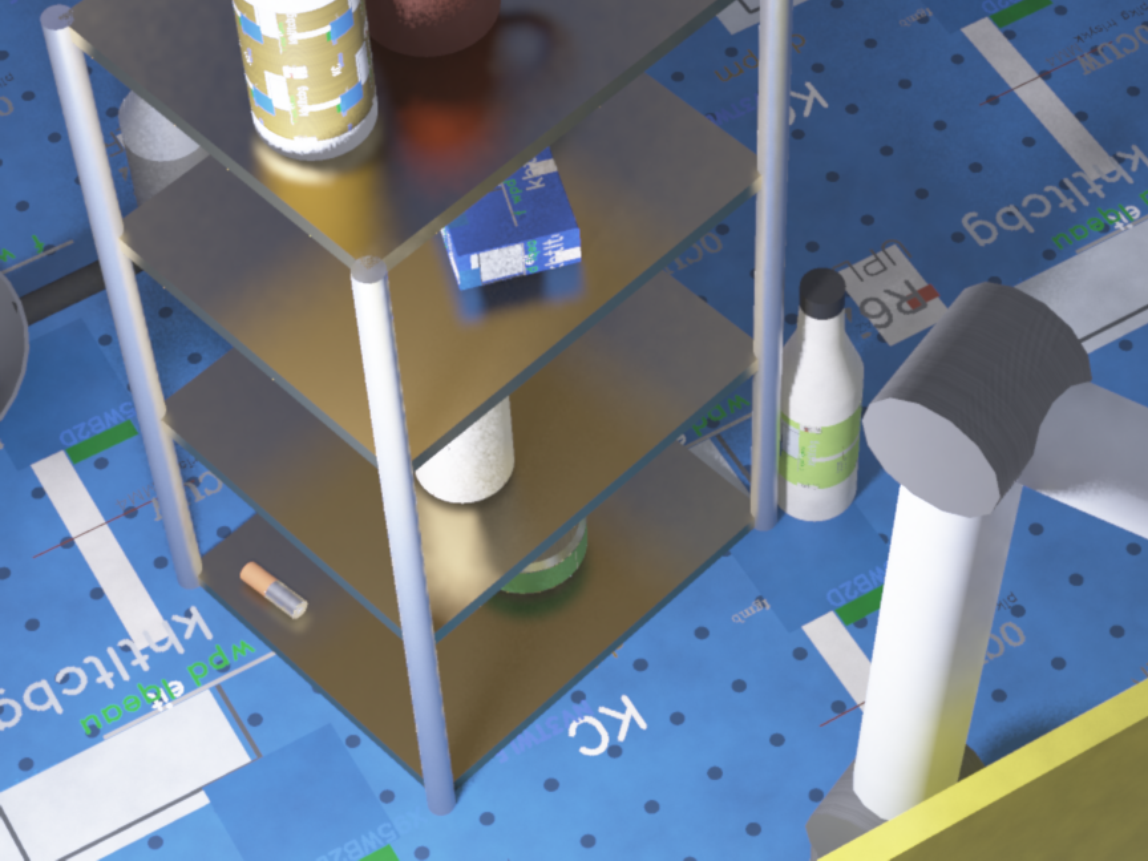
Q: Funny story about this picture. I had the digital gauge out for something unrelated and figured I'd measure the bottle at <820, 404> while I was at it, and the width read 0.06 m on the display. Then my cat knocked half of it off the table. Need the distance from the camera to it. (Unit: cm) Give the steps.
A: True size ≈ 6.0 cm (given)
Edge pixels: (782, 392), (862, 395)
Apparent size = sqrt((862 - 782)^2 + (395 - 392)^2) = 80 px
Focal length ≈ 3300 px
Depth = focal length * true size / apparent size = 3300 * 6.0 / 80 = 247.5 cm
